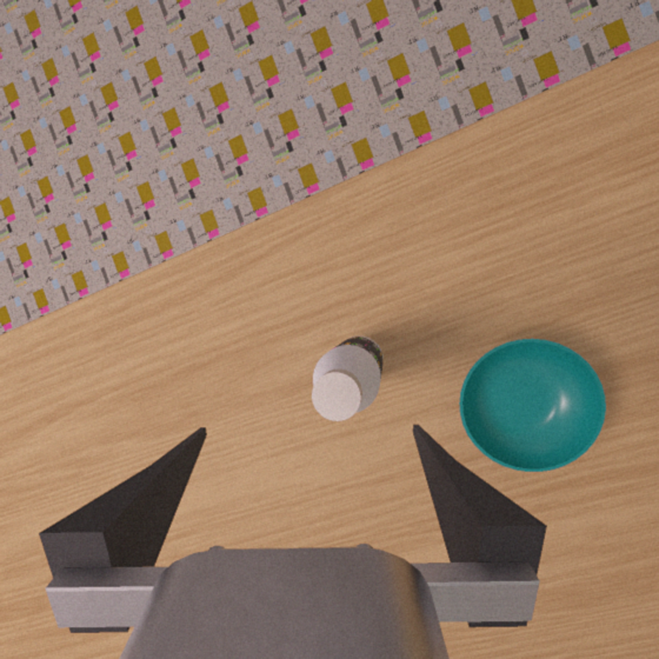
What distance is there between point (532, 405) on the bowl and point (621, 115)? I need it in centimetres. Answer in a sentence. Measured in 3D, the distance from point (532, 405) on the bowl to point (621, 115) is 27.5 centimeters.
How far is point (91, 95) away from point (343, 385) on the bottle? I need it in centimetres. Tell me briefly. Straight-line distance, point (343, 385) on the bottle to point (91, 95): 143 centimeters.
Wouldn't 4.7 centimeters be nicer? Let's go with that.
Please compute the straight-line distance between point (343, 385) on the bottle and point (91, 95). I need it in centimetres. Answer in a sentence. The straight-line distance between point (343, 385) on the bottle and point (91, 95) is 143 centimeters.
